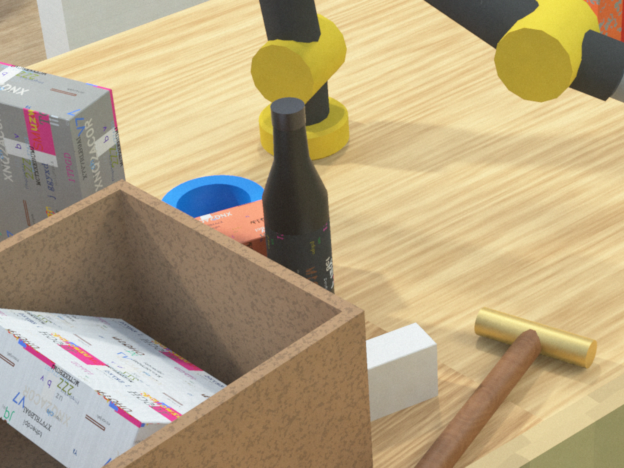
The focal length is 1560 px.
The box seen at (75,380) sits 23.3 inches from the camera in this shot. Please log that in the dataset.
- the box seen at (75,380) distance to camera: 23.3 inches.
